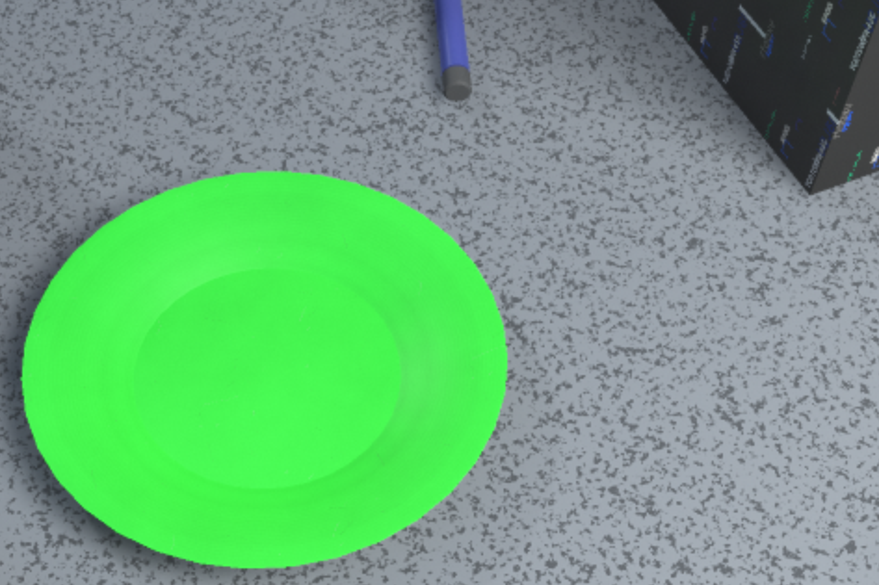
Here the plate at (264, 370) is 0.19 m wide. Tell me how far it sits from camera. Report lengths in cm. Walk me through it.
True size = 19.0 cm (your figure)
Edge pixels: (23, 369), (506, 369)
Size in pixels = 506 − 23 = 483 px
Focal length ≈ 1460 px
Depth = focal length × true size / size in pixels = 1460 × 19.0 / 483 = 57.4 cm
